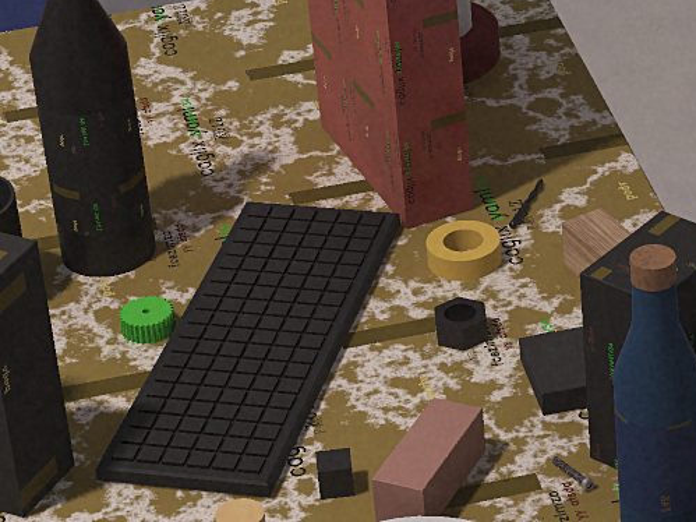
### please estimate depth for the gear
230 cm, roughly.

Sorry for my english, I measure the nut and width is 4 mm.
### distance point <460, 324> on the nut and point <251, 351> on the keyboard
Straight line: 16 cm.

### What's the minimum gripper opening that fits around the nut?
I think there's been a mix-up: it looks like 4 cm, not 4 mm.

